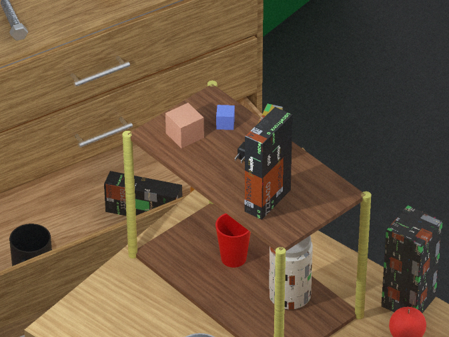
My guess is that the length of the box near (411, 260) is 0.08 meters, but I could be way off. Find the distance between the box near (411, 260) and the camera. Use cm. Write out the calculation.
True span ~ 18.8 cm
Opposite edges: (407, 306), (416, 209)
Span in pixels = sqrt((416 - 407)**2 + (306 - 209)**2) = 97 px
Focal length ~ 2240 px
Distance = focal length * true span / span in pixels = 2240 * 18.8 / 97 = 434.1 cm
